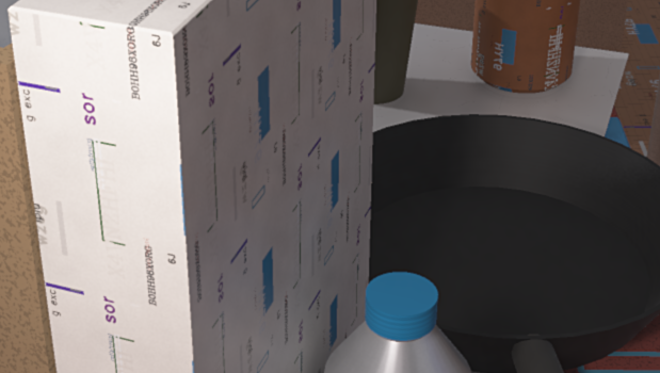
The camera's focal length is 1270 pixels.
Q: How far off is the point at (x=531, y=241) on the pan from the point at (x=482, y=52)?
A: About 8.7 inches.
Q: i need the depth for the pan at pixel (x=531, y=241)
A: About 31.9 inches.
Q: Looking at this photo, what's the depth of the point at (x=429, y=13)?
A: About 90.2 inches.
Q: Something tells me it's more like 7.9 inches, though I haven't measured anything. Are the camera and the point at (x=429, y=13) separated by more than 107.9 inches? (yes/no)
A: No.
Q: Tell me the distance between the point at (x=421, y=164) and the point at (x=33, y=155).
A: About 18.9 inches.
